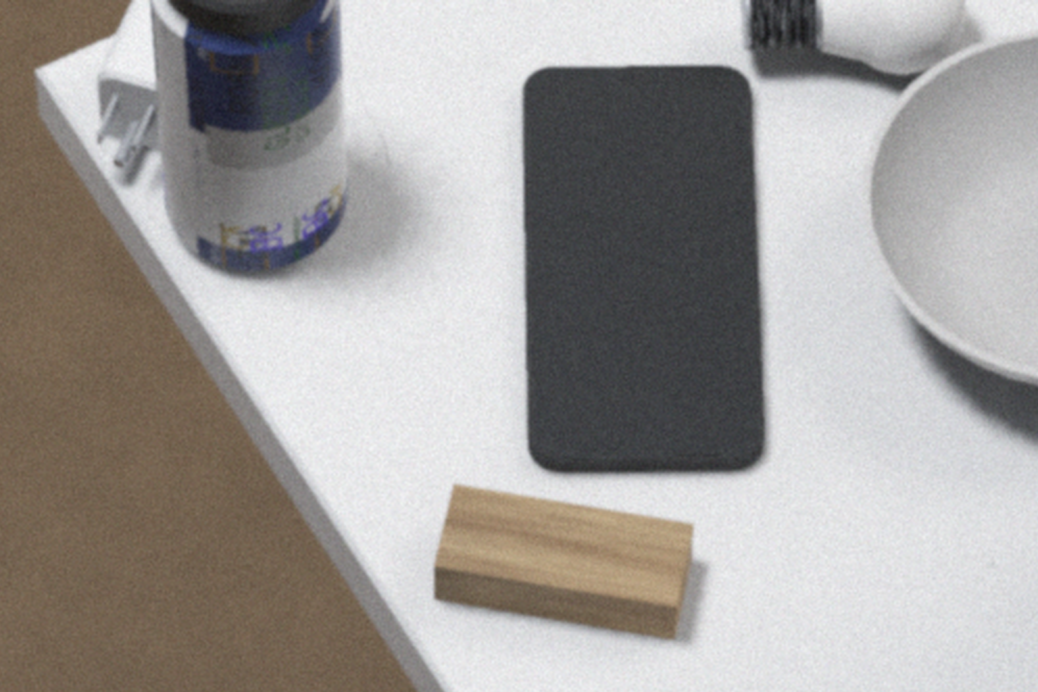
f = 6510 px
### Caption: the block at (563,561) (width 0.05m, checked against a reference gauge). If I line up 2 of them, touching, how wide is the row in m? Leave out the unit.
0.1

